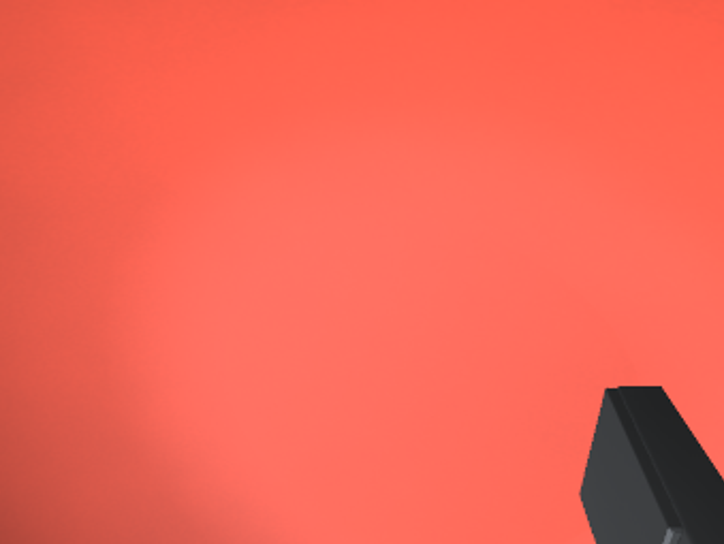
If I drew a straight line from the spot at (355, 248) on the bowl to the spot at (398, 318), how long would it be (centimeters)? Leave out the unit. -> 1.4
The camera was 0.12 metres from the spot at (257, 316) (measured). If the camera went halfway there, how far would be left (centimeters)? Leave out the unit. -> 6
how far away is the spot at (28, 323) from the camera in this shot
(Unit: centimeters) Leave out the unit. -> 11.7
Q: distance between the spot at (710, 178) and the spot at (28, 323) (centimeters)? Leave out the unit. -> 10.2
